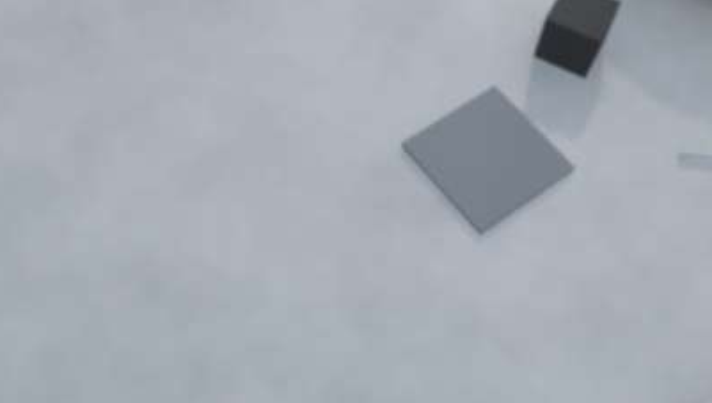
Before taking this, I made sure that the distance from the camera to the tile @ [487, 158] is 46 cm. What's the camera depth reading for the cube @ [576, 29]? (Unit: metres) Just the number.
0.467
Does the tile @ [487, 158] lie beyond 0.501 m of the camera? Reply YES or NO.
NO
